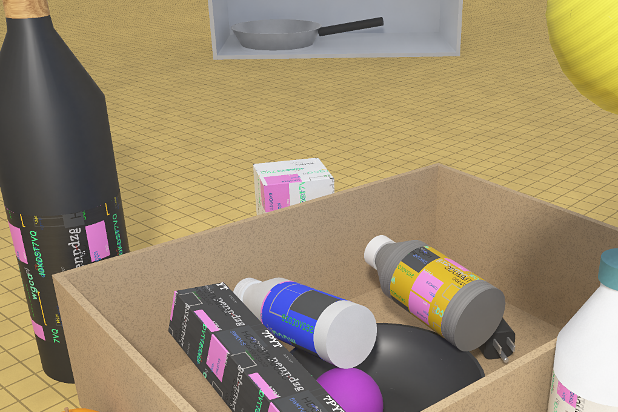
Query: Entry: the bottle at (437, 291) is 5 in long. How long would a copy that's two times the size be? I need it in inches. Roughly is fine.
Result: 10 in
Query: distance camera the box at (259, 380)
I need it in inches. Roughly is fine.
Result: 18 in
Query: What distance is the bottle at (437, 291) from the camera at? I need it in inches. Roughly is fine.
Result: 21 in
